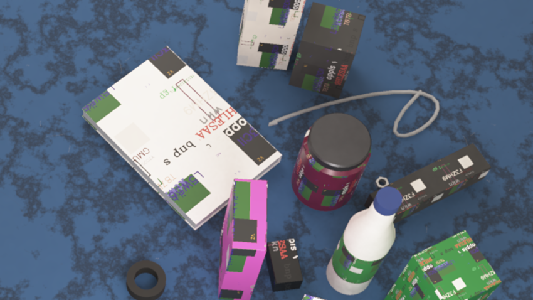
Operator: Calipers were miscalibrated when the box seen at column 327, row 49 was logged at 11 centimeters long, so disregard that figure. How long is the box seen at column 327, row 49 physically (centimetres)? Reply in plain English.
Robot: Around 13 centimeters, longest side.
